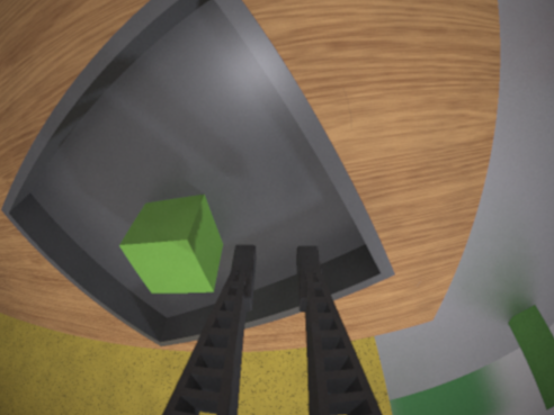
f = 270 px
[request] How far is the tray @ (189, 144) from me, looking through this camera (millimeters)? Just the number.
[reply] 108
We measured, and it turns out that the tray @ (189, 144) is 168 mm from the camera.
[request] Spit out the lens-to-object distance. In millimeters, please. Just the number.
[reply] 168
